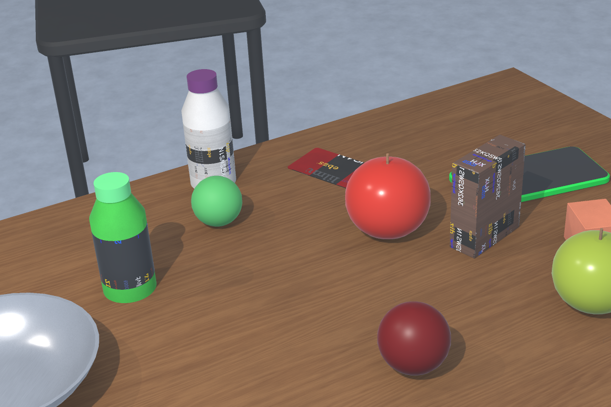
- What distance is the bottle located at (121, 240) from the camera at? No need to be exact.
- 33 in
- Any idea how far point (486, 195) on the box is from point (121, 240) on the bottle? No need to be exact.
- 13 in
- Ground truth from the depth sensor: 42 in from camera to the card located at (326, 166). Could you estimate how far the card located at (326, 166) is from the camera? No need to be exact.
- 42 in
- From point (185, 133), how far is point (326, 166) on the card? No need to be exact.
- 6 in
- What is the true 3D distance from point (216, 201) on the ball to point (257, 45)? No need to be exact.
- 40 in
